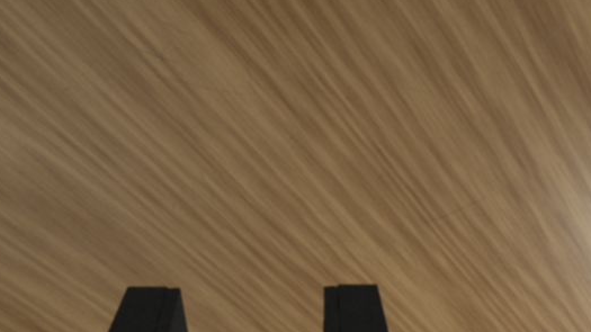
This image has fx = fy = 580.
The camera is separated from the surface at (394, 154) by 188 millimeters.
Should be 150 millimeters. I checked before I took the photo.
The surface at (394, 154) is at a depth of 150 millimeters.
